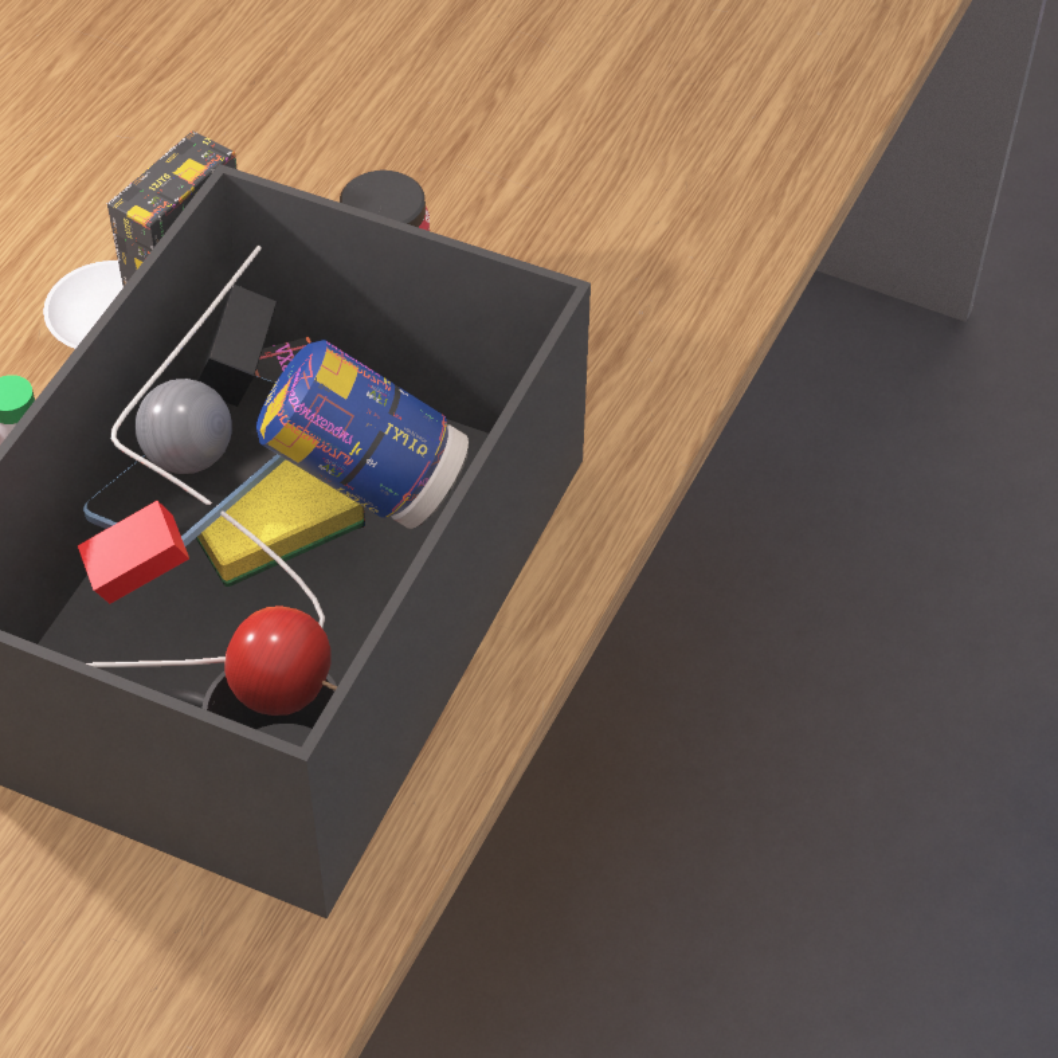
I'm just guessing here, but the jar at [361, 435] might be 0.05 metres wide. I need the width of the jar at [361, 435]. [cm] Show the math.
Distance from the camera ≈ 129.3 cm
Endpoints: (332, 487), (395, 385)
Size in the image = √((395 - 332)² + (487 - 385)²) = 120 px
Focal length ≈ 2200 px
True size = distance from the camera · size in the image / focal length = 129.3 · 120 / 2200 = 7.1 cm
